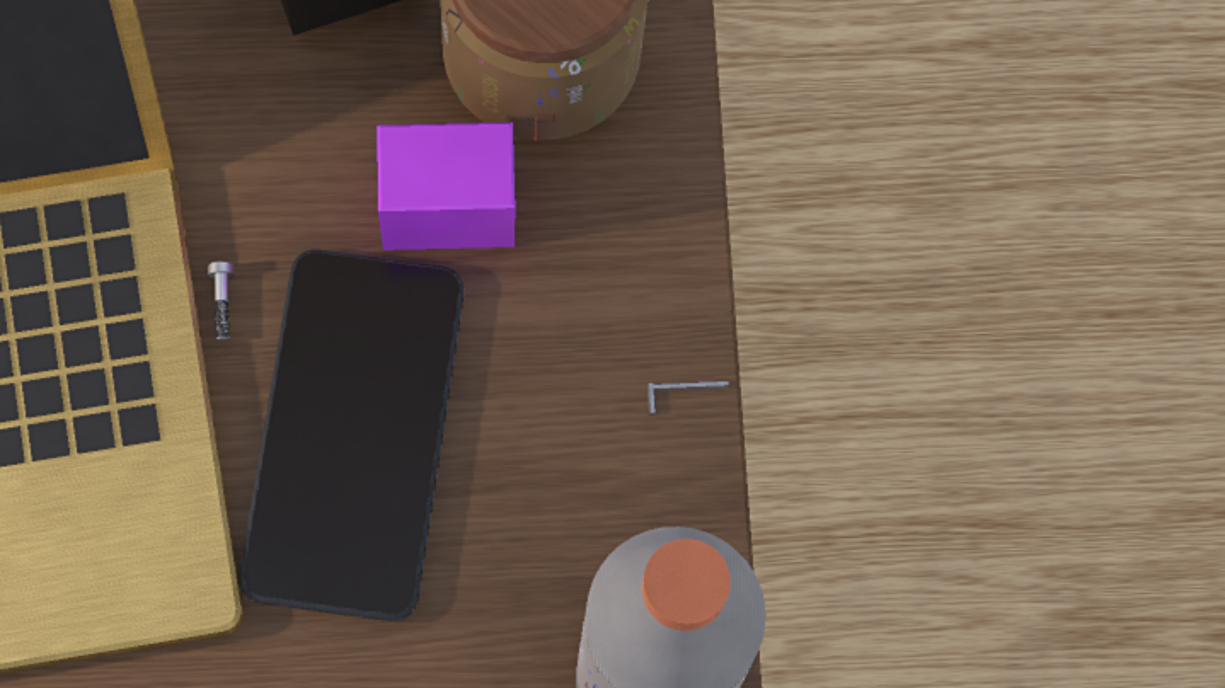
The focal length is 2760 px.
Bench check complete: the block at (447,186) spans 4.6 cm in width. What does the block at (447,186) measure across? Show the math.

Real span = 4.6 cm (given)
So the width is 4.6 cm.
